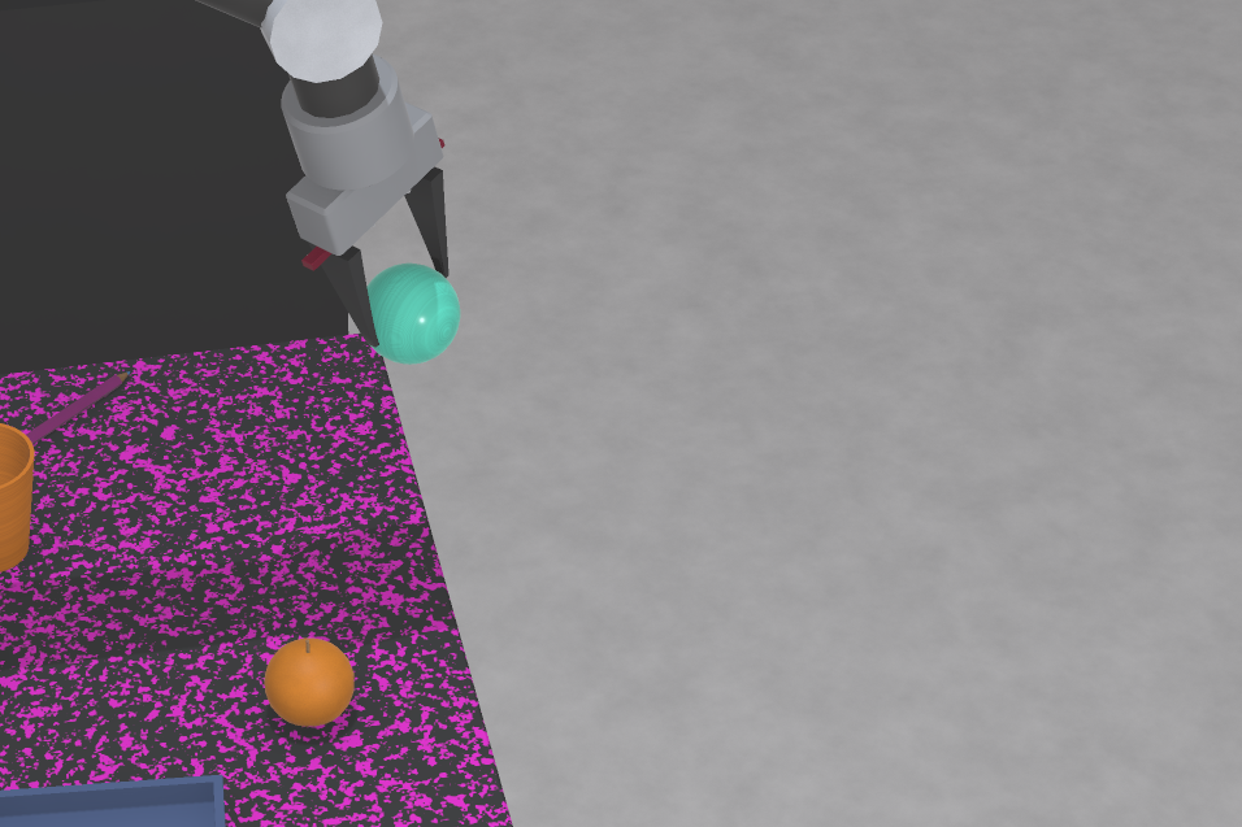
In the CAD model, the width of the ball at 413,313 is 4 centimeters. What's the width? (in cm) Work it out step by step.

Physical span = 4.0 cm (your figure)
There's nothing to calculate: the width is 4.0 cm.
